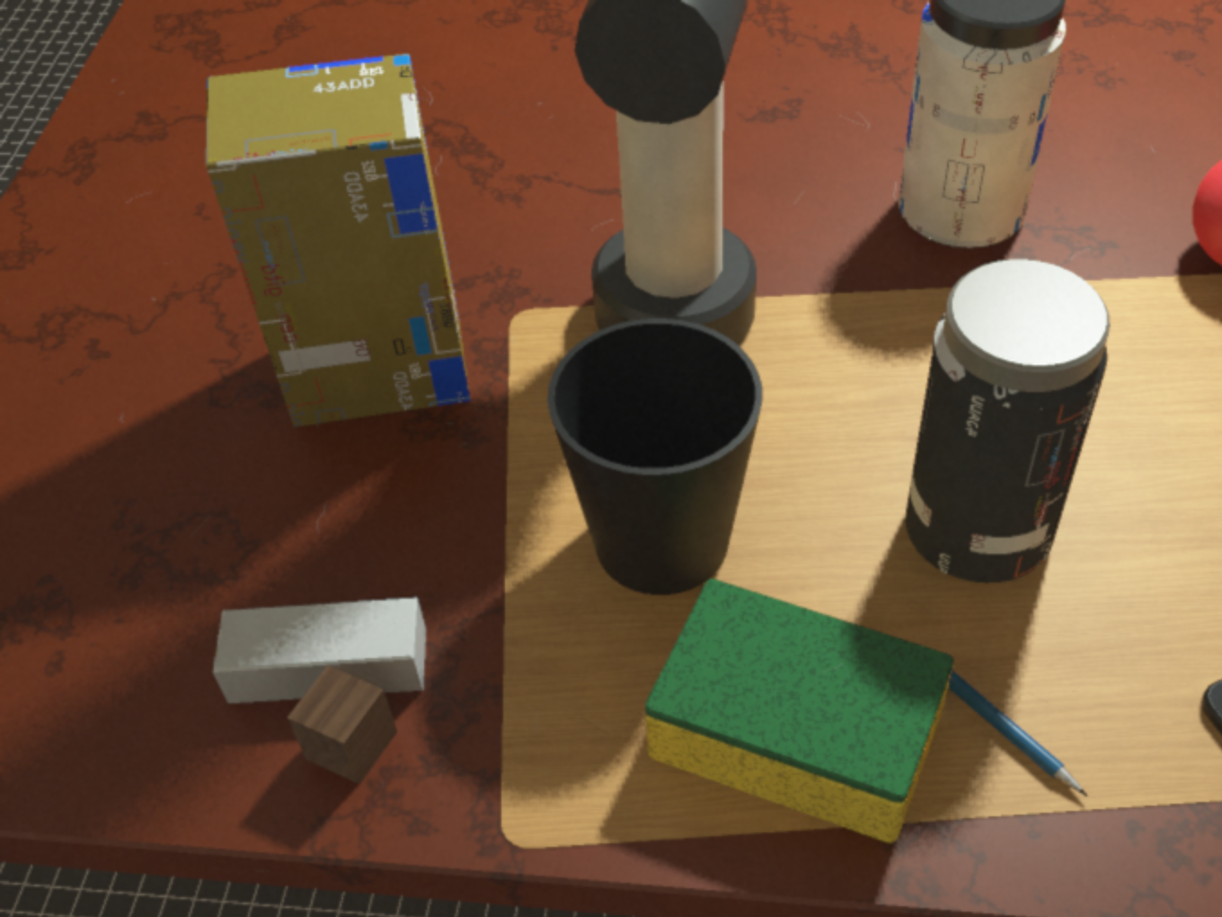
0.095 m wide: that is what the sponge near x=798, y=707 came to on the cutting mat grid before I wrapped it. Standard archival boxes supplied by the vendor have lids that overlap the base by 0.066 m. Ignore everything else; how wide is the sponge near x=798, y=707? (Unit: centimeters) 9.5
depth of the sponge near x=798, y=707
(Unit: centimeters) 49.8
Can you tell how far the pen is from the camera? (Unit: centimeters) 52.5
